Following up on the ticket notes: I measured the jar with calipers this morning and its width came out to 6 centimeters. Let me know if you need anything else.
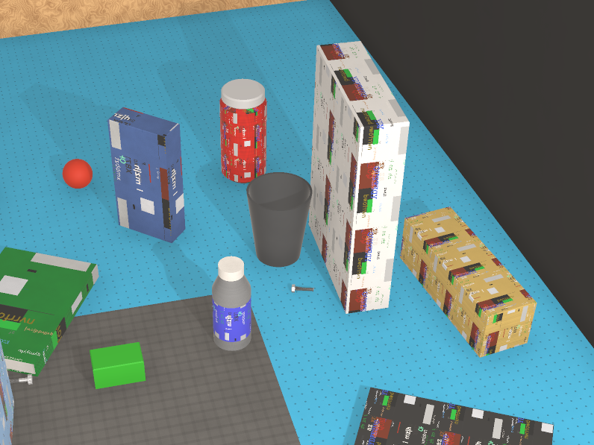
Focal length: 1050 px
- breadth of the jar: 6 centimeters.
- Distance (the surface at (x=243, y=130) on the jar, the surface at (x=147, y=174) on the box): 16 centimeters.
